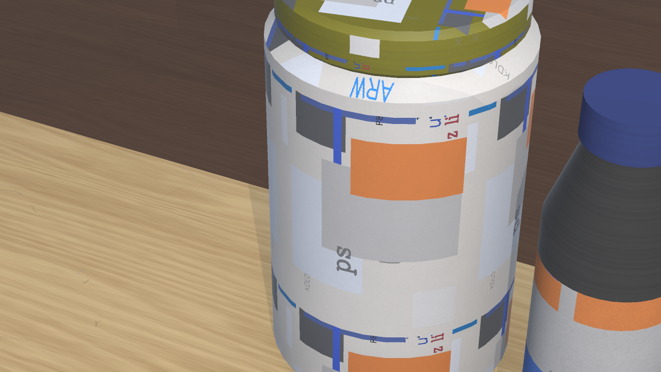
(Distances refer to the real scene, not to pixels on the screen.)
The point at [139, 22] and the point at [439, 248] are 205.9 centimetres apart.
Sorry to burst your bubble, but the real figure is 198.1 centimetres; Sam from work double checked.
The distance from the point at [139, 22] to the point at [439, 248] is 198.1 centimetres.
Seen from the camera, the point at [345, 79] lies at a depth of 35.8 centimetres.
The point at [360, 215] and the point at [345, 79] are 4.3 centimetres apart.
